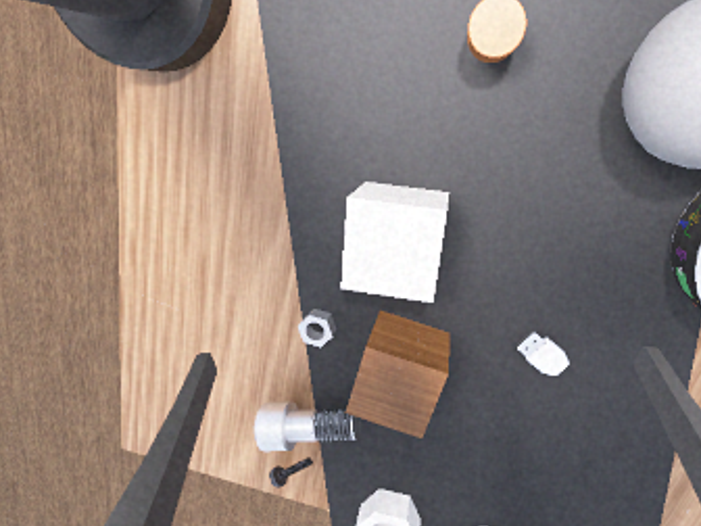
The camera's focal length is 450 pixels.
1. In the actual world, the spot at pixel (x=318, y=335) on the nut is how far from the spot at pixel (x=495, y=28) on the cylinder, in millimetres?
Estimated: 191 mm.
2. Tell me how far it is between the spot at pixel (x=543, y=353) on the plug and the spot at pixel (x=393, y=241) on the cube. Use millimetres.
It's about 115 mm.
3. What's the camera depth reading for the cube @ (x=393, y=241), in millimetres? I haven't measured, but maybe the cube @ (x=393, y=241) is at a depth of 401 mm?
About 208 mm from the camera.
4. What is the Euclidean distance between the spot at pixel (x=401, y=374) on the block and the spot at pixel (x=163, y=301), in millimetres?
170 mm or so.
